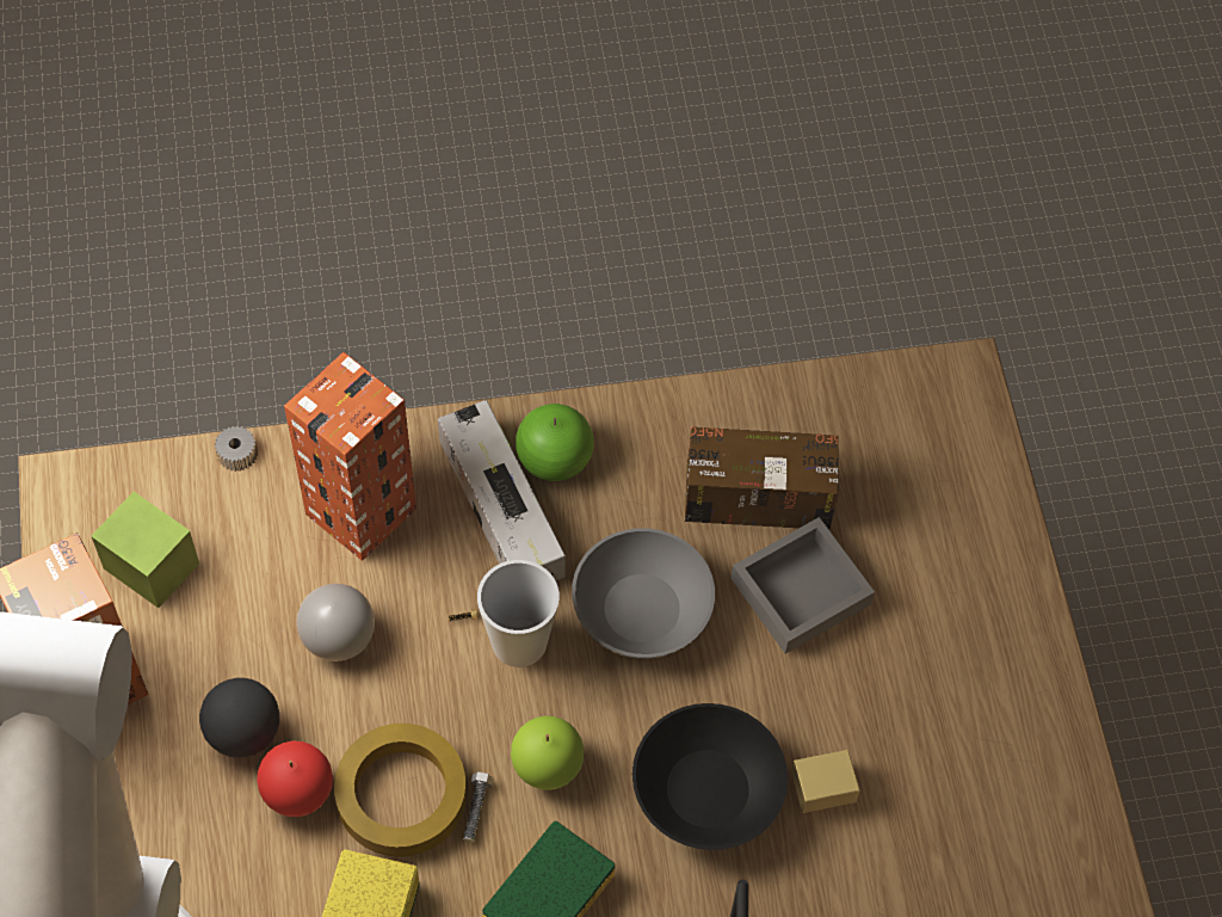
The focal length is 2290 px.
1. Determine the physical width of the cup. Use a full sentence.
For the cup, the width is 6 centimeters.
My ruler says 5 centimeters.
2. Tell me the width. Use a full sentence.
The width across the cup works out to 5 centimeters.
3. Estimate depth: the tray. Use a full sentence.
The tray has a depth from the camera of 162 centimeters.
